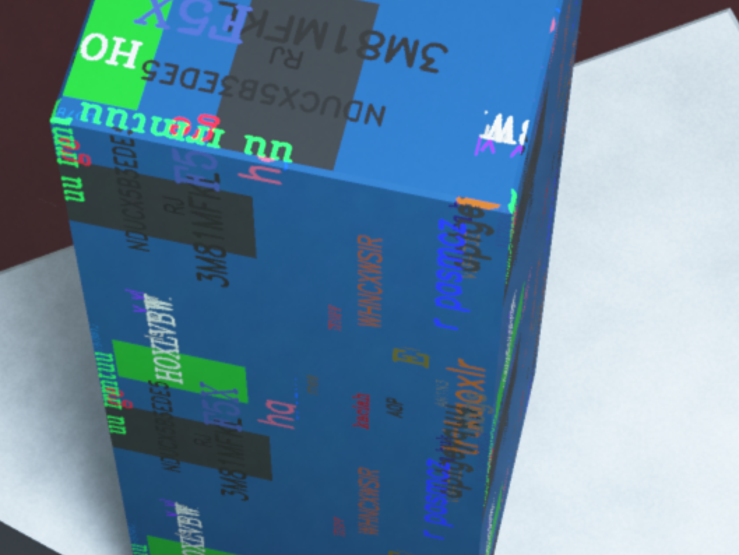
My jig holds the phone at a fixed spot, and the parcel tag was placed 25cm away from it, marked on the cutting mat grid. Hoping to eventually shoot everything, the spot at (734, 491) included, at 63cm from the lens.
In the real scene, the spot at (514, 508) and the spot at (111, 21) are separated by 21cm, point to point.
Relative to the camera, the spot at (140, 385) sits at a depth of 49cm.
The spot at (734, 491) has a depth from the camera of 61cm.
